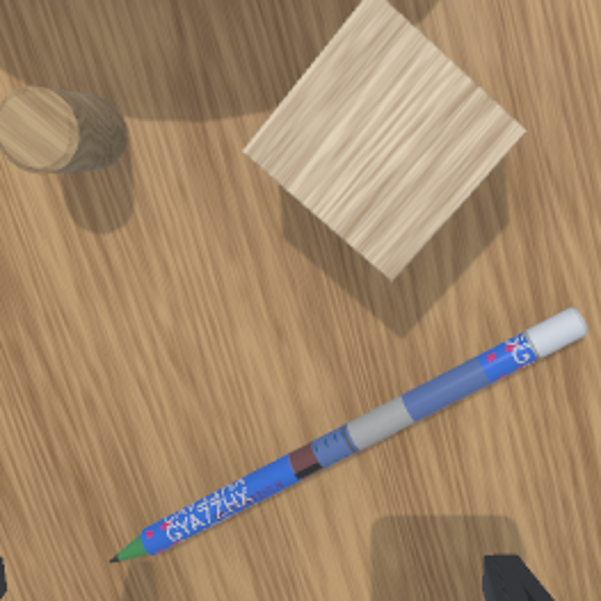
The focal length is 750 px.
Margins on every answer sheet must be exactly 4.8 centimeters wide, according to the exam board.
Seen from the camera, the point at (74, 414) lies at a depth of 21.6 centimeters.
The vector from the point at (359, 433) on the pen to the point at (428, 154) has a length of 8.1 centimeters.
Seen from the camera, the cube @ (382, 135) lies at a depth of 14.9 centimeters.
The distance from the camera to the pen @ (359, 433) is 19.6 centimeters.
